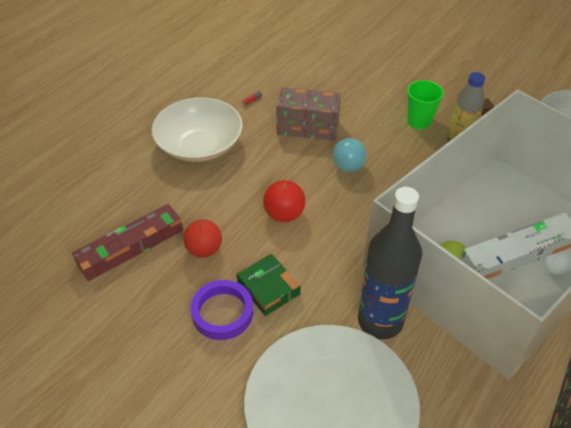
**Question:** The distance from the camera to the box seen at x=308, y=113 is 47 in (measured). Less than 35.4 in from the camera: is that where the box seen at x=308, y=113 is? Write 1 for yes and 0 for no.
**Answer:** 0

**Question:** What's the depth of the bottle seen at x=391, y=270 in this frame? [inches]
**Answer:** 32.3

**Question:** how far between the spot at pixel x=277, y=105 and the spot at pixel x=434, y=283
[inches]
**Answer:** 18.5

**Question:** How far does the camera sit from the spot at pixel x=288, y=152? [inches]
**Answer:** 47.8

